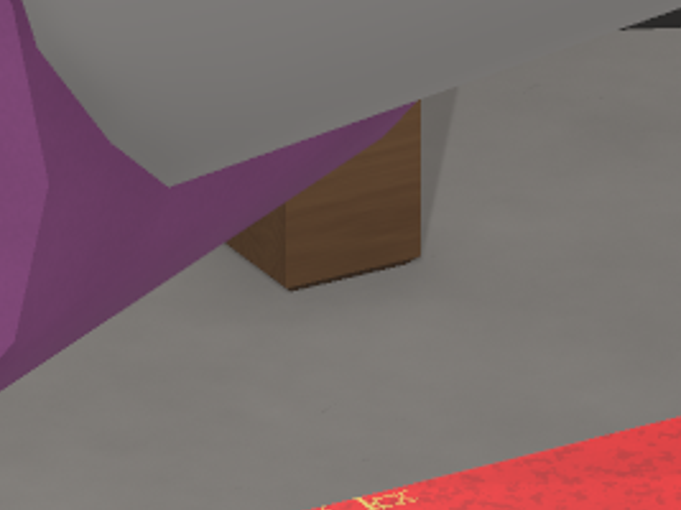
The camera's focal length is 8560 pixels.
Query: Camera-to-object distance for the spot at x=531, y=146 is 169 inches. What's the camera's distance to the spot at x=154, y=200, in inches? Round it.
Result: 58 inches
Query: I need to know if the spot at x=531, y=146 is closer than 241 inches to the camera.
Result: yes
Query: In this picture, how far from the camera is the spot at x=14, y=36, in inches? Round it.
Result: 56 inches
